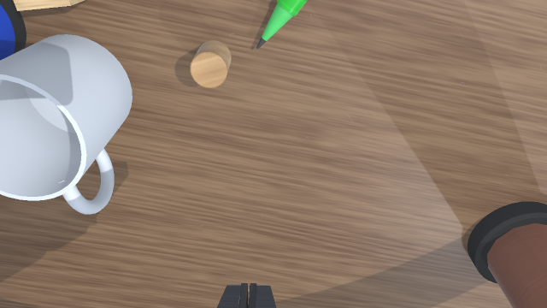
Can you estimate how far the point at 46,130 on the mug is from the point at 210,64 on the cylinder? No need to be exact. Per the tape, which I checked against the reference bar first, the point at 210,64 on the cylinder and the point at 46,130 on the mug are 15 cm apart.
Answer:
15 cm.
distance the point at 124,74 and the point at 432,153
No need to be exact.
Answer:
26 cm.
